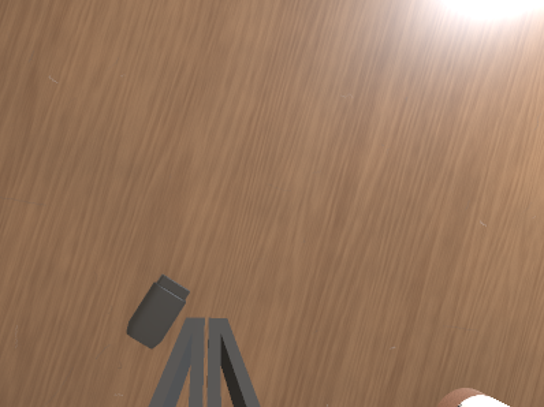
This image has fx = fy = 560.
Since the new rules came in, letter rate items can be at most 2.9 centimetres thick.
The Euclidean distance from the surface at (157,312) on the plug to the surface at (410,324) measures 16.7 centimetres.
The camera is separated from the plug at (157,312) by 31.5 centimetres.
